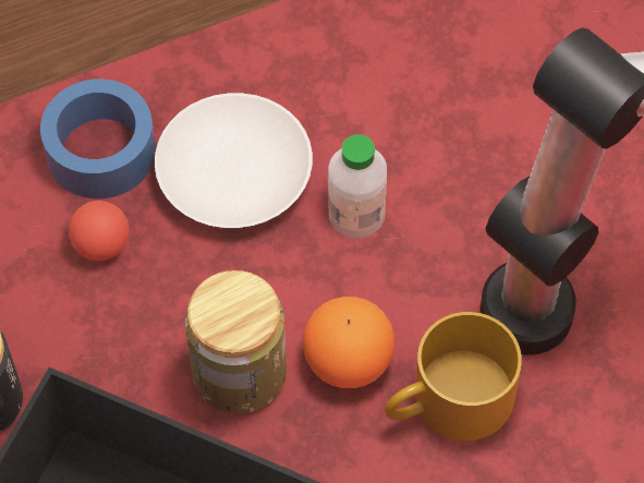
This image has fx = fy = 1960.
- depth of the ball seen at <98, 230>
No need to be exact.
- 1.8m
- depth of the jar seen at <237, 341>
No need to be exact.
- 1.7m
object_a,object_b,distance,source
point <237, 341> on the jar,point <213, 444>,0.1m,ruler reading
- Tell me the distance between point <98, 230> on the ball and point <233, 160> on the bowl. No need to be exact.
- 0.2m
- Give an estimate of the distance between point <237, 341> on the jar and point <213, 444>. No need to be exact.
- 0.1m
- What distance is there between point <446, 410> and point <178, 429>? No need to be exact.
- 0.3m
